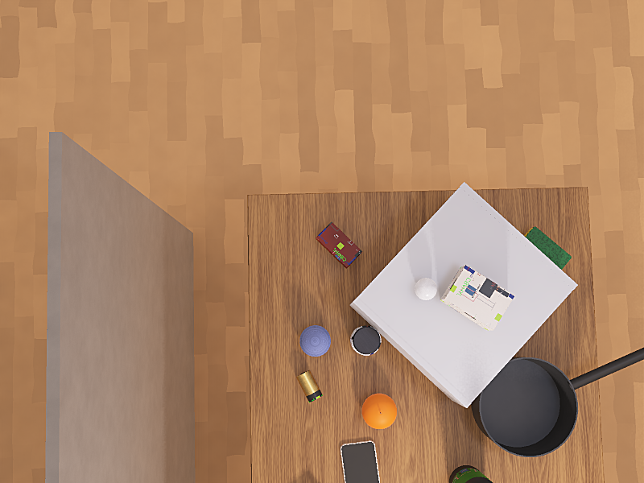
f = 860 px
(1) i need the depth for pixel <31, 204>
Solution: Around 2.68 metres
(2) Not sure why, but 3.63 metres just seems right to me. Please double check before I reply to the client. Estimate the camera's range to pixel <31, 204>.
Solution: Around 2.68 metres
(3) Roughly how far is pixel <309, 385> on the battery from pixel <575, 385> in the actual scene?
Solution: Around 0.55 metres
